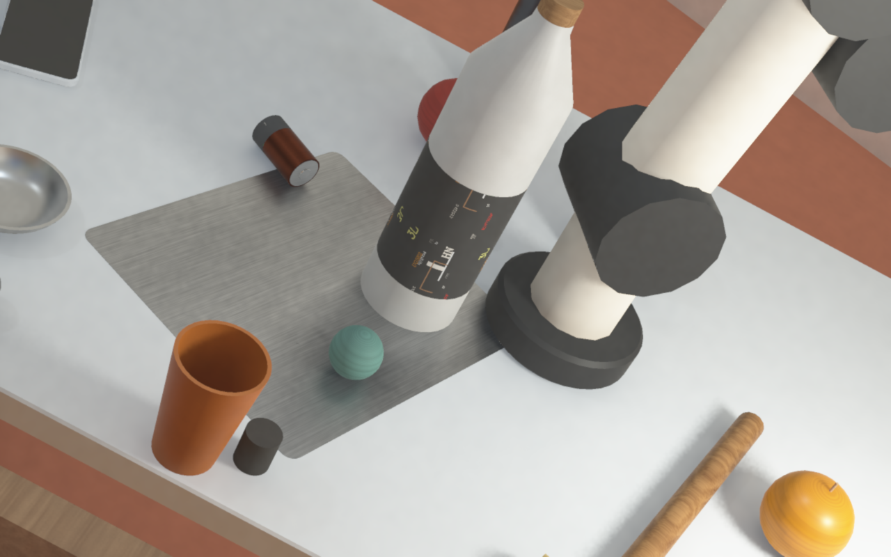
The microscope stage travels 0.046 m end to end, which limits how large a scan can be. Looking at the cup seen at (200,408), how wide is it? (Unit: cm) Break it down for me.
Distance ~ 91.2 cm
Opposite edges: (164, 389), (249, 408)
Span in pixels = sqrt((249 - 164)**2 + (408 - 389)**2) = 87 px
Focal length ~ 1380 px
Actual span = distance * span in pixels / focal length = 91.2 * 87 / 1380 = 5.7 cm
